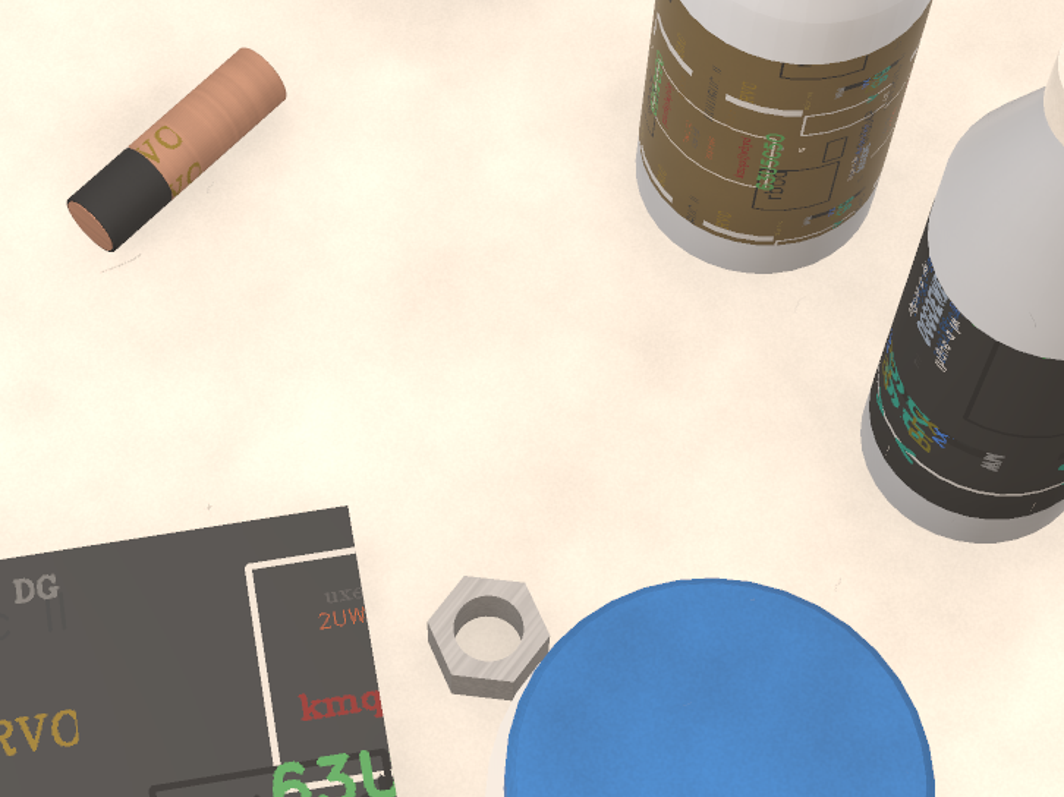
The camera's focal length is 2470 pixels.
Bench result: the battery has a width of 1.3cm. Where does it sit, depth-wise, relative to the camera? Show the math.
Physical span ≈ 1.3 cm, as given
Edges: (155, 123), (199, 174)
Apparent span = √((199 − 155)² + (174 − 123)²) = 67 px
Depth = focal length × physical span ÷ apparent span = 2470 × 1.3 ÷ 67 = 47.9 cm
